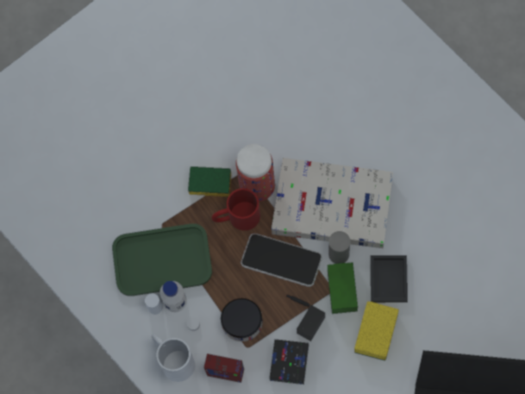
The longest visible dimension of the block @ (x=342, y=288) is 0.1 metres.
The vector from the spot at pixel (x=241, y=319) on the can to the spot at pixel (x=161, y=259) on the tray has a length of 0.2 metres.
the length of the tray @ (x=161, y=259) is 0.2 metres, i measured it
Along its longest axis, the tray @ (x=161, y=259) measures 0.2 metres.
